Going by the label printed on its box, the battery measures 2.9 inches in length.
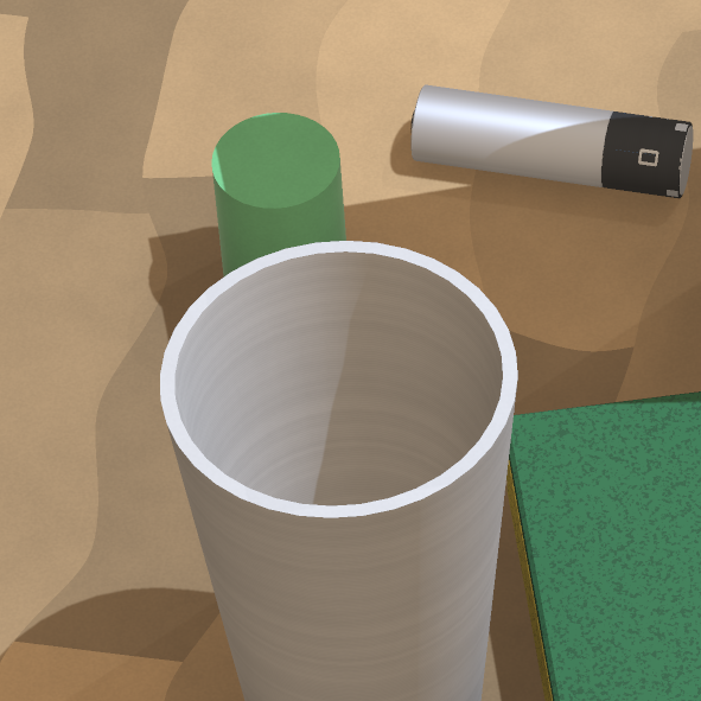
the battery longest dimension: 2.9 inches.
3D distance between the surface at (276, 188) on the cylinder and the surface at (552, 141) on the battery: 3.3 inches.
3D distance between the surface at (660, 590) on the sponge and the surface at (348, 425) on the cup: 3.4 inches.
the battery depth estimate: 51.6 inches.
